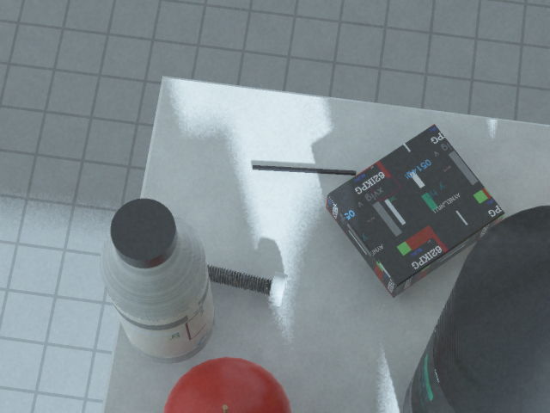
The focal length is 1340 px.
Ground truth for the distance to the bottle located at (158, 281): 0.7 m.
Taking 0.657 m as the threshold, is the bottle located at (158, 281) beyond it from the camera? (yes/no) Yes
